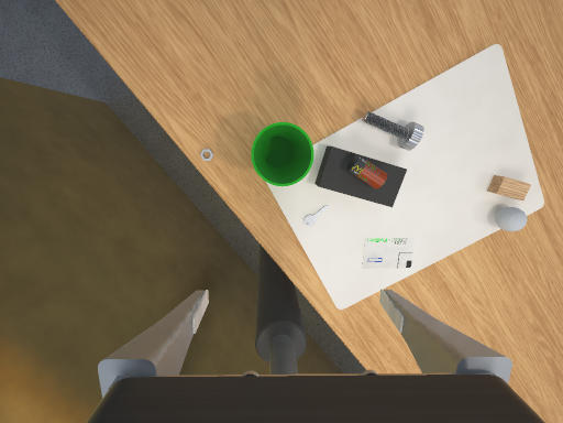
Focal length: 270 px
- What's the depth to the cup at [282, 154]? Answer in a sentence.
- Relative to the camera, the cup at [282, 154] sits at a depth of 40.7 centimetres.
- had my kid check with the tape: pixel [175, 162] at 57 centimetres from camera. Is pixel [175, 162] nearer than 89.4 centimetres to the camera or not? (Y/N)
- Y
